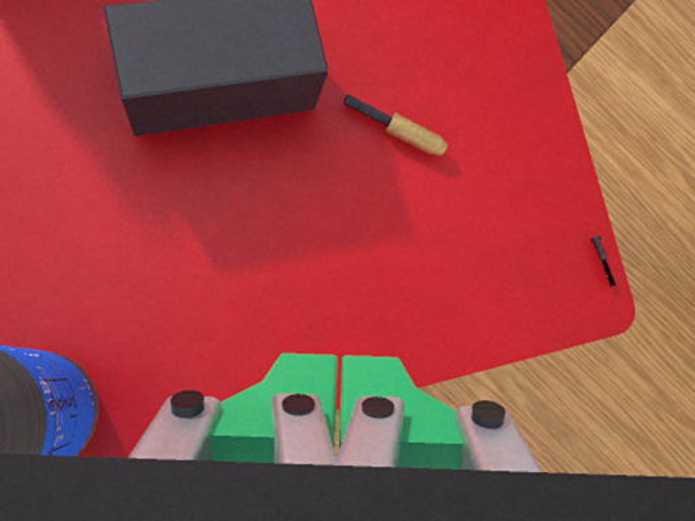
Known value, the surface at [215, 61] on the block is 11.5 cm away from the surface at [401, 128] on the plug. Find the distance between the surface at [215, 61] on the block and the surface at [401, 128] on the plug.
11.5 cm
